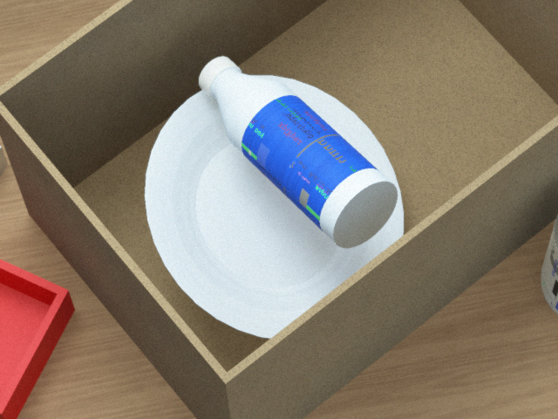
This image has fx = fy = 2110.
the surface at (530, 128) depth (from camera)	1.6 meters
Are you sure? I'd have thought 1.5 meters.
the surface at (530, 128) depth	1.6 meters
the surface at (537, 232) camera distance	1.6 meters
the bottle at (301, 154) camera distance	1.5 meters
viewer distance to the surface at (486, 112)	1.6 meters
